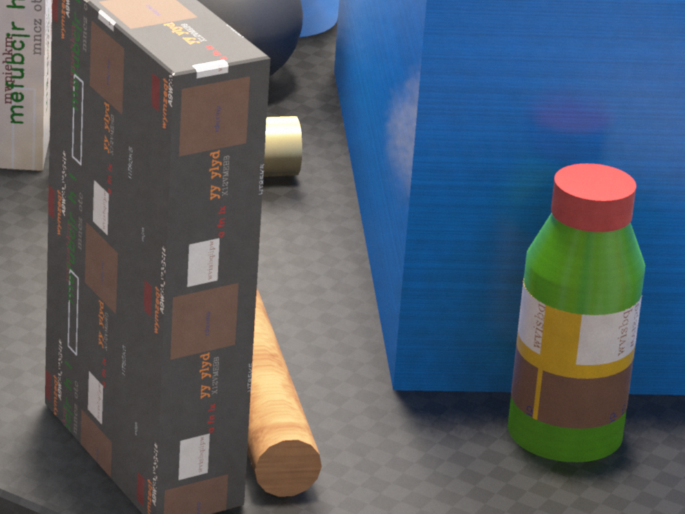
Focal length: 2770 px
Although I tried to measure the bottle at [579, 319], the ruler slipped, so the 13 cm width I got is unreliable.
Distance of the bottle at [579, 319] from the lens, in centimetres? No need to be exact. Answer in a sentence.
The bottle at [579, 319] has a depth from the camera of 102 cm.
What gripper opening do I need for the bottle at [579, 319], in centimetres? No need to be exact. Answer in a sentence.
In reality, the bottle at [579, 319] is 4 cm wide.
